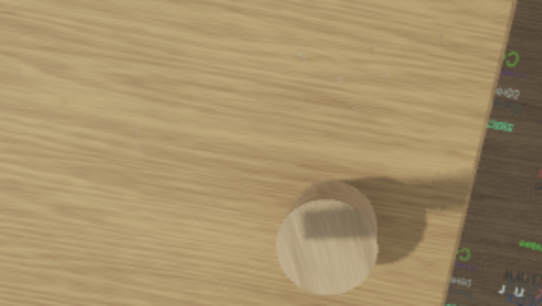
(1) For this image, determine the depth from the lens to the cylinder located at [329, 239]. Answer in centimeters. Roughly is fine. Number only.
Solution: 19
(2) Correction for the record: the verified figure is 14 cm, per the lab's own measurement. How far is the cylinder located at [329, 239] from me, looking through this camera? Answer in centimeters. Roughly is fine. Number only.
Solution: 14
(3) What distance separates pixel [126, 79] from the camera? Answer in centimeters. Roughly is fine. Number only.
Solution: 16
